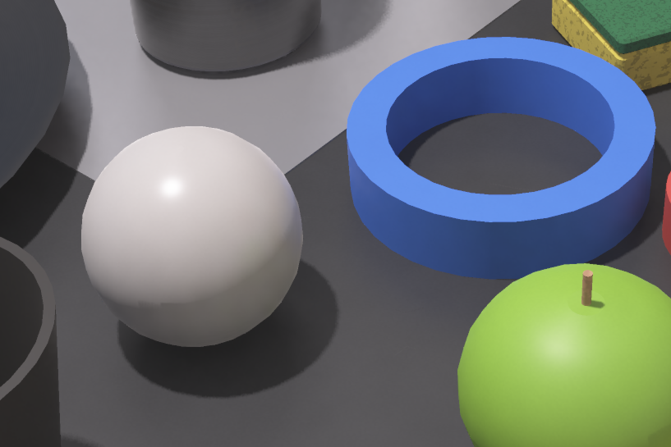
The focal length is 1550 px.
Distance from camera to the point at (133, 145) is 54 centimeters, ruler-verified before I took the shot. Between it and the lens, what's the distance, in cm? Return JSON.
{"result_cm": 54}
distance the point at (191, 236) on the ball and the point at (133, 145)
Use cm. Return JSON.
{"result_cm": 4.7}
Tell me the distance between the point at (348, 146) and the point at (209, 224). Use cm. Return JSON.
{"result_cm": 10.8}
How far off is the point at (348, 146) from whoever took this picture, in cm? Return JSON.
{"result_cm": 60.7}
